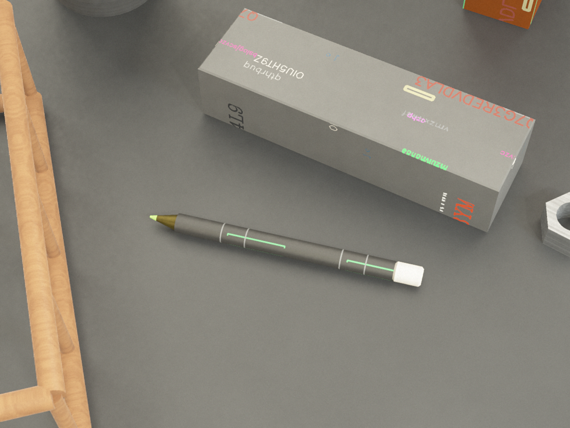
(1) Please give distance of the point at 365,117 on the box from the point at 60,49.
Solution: roughly 18.6 centimeters
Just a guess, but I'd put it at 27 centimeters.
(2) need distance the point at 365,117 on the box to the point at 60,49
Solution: Around 18.6 centimeters.
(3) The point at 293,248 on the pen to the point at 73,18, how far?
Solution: Just about 20.2 centimeters.
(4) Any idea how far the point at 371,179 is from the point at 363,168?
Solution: 0.9 centimeters
